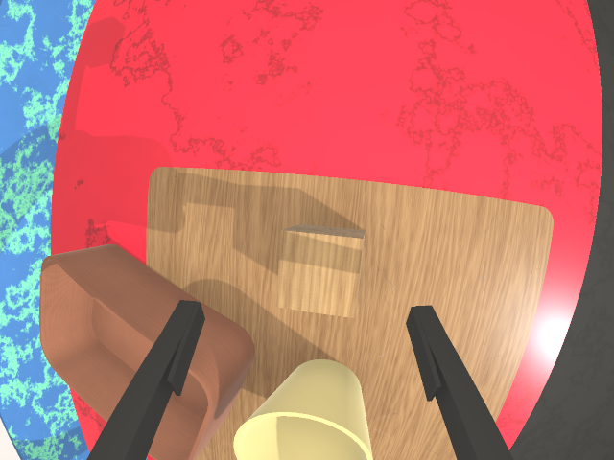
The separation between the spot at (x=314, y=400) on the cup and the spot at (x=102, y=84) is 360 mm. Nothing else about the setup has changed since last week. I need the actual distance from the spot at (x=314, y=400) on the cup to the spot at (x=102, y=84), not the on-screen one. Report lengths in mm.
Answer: 360 mm
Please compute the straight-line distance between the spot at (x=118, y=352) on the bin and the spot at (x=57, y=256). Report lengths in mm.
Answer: around 143 mm
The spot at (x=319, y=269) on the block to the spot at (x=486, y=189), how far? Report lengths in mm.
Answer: around 135 mm
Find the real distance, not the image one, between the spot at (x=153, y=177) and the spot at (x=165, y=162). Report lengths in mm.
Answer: around 18 mm
